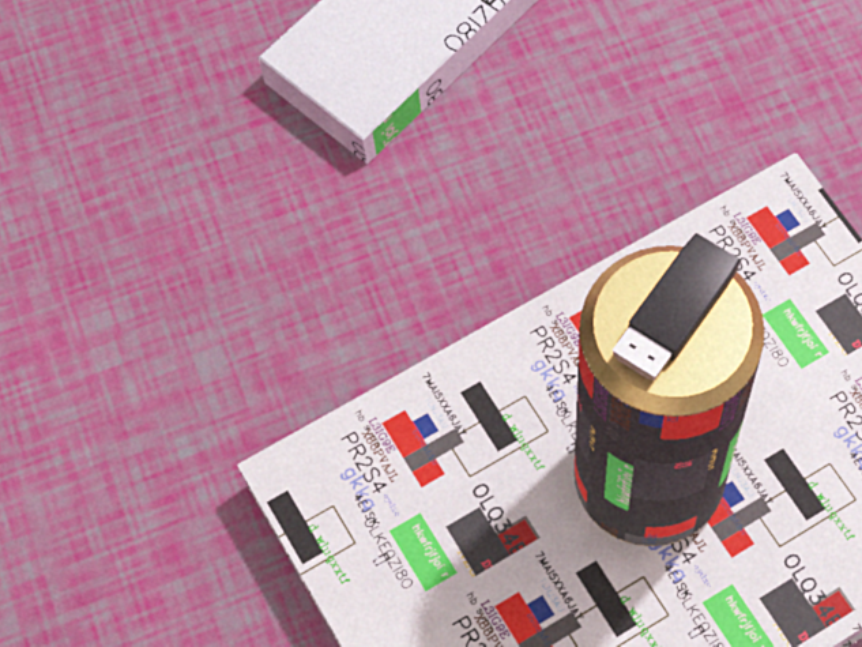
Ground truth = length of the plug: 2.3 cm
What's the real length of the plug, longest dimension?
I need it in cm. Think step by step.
Real size ≈ 2.3 cm (your figure)
No estimate is needed, so the answer is 2.3 cm.
